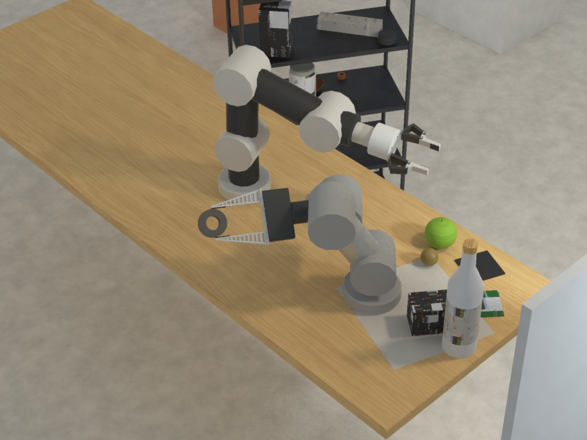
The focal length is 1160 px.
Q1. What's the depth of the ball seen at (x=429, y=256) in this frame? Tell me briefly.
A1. 2.72 m, roughly.

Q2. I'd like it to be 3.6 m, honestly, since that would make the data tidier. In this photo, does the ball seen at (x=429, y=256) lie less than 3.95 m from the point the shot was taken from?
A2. yes

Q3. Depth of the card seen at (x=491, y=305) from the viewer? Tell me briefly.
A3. Somewhere near 2.64 m.

